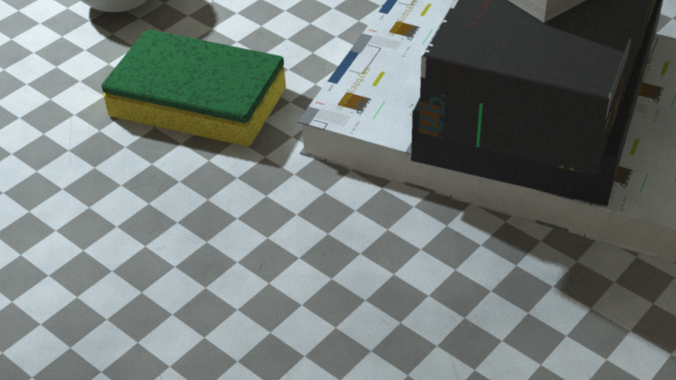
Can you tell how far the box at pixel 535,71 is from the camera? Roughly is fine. 50cm
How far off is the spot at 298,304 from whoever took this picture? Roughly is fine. 55cm
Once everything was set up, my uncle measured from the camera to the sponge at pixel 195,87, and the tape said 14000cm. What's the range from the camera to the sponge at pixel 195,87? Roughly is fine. I think there's been a mix-up: it looks like 64cm, not 14000cm.
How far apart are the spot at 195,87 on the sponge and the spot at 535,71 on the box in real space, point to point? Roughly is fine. 22cm
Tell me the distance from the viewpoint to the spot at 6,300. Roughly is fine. 56cm
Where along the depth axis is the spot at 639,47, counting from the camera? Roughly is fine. 60cm
